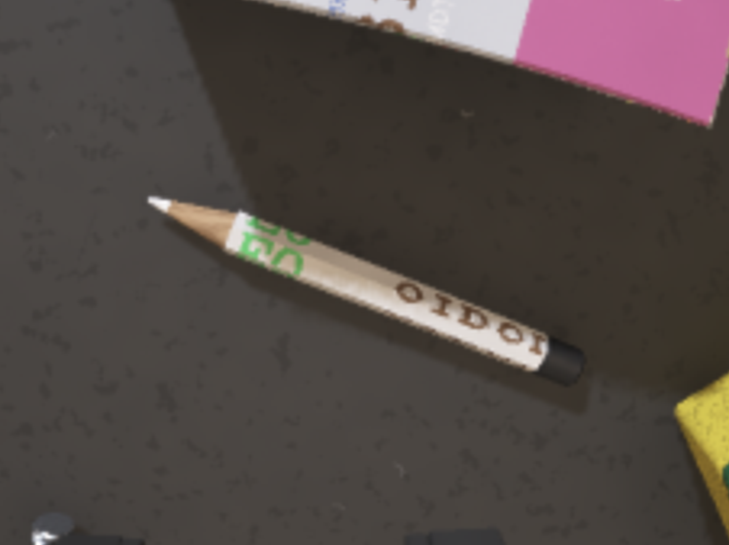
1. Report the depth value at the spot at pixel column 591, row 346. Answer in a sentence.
That's 210 mm.
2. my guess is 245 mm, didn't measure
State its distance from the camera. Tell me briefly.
Roughly 210 mm.
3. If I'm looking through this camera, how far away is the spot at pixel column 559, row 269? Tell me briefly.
204 mm, roughly.
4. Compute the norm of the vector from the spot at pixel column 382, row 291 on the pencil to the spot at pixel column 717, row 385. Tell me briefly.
Estimated: 94 mm.
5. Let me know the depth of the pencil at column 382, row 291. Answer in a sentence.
The pencil at column 382, row 291 sits about 195 mm away.
